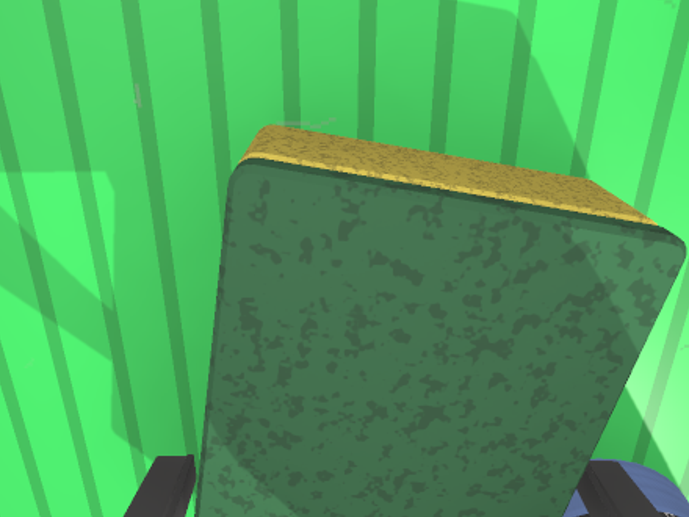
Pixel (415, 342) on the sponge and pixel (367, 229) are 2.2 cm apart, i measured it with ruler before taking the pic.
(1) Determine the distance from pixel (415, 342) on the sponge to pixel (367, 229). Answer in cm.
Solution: 2.2 cm
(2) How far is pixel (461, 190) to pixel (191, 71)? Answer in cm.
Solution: 5.8 cm
